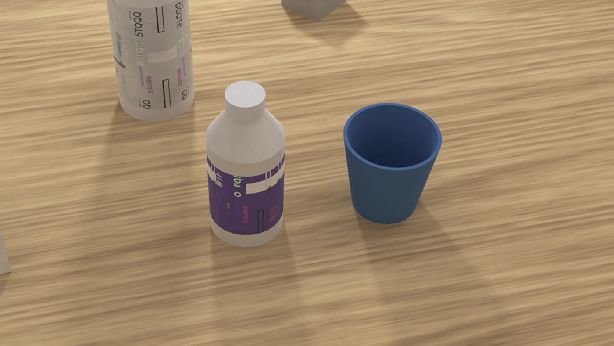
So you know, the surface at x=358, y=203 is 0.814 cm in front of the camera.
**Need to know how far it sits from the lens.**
I think there's been a mix-up: it looks like 0.814 m, not 0.814 cm.

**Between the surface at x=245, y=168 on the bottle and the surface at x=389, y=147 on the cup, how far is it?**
0.157 m

